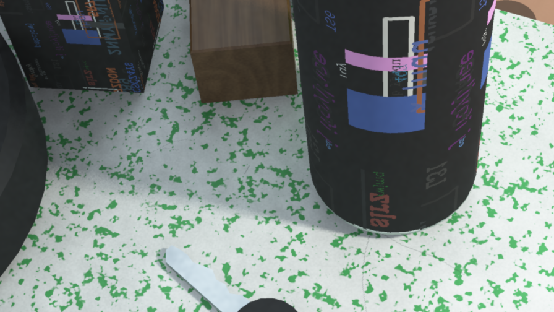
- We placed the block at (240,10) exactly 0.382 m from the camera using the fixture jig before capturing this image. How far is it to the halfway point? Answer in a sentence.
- It works out to 0.191 m.
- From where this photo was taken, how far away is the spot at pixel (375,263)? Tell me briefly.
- 0.357 m.
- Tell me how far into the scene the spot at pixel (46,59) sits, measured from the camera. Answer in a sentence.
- The camera is 0.392 m from the spot at pixel (46,59).
